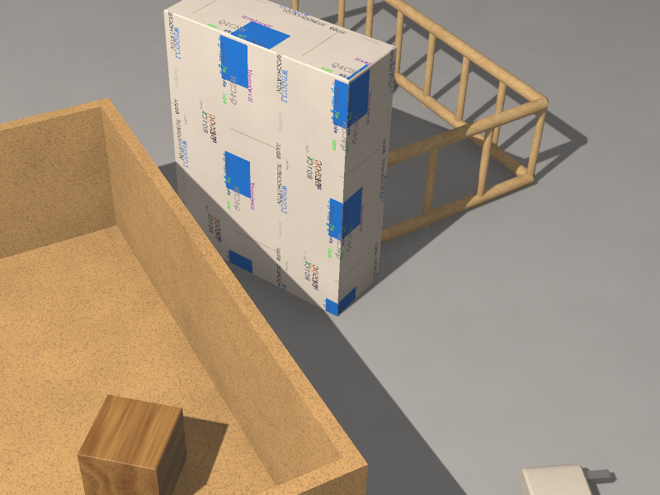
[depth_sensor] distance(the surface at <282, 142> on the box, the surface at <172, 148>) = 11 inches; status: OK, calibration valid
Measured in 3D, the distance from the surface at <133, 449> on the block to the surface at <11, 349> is 7.5 inches.
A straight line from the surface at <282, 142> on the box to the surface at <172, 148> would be 11 inches long.
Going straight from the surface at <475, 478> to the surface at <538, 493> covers 1.9 inches.
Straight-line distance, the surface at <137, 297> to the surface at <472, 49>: 16 inches.
